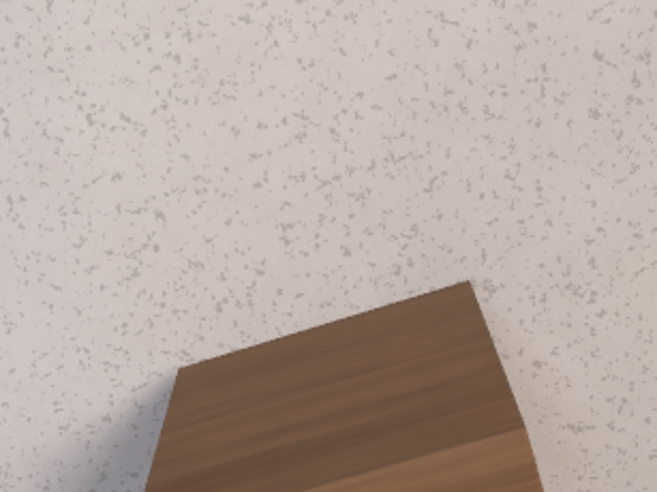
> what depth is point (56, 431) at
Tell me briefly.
The distance from the camera to point (56, 431) is 22.5 cm.
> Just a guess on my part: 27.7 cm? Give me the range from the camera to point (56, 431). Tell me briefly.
Point (56, 431) sits 22.5 cm from the camera.
